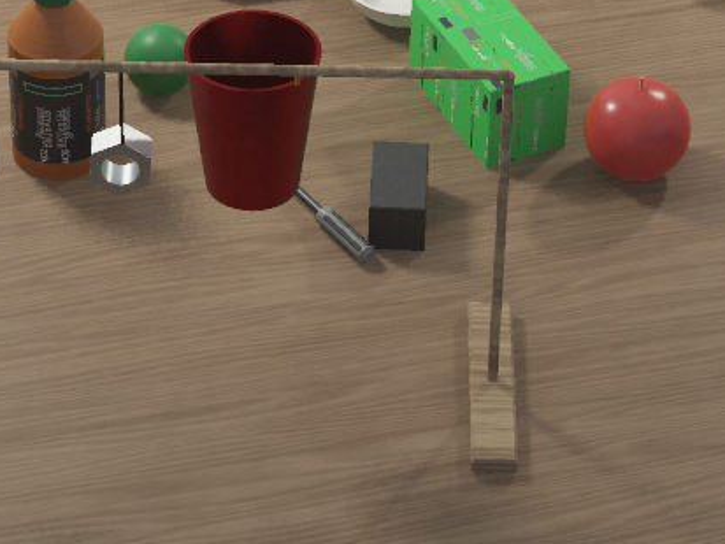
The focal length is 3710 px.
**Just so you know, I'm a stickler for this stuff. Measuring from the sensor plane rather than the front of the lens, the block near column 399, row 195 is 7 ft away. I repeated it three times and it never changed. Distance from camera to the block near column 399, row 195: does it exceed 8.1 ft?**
No.

